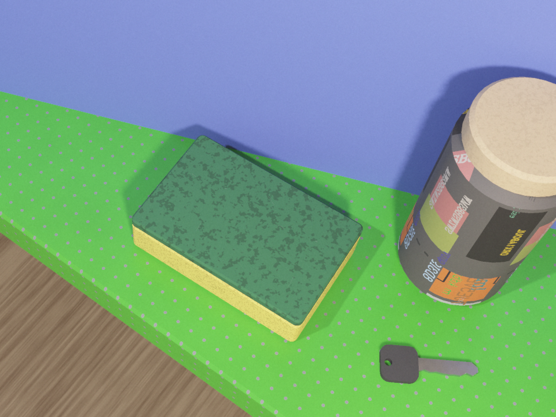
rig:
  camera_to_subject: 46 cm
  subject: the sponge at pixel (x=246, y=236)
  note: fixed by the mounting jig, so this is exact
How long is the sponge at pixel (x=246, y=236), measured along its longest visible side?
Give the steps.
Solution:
Depth: about 46.0 cm (your figure)
Edge pixels: (162, 180), (331, 286)
Apparent size = sqrt((331 - 162)^2 + (286 - 180)^2) = 199 px
Focal length: about 850 px
Actual size = depth * apparent size / focal length = 46.0 * 199 / 850 = 10.8 cm
